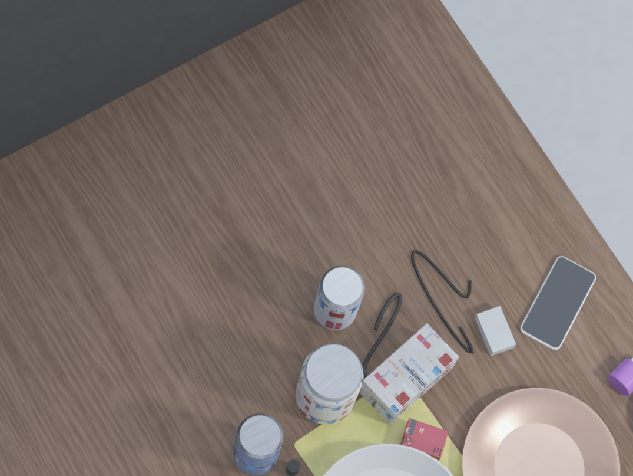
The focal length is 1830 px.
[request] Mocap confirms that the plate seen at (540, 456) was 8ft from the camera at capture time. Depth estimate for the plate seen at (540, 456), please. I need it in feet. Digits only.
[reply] 8
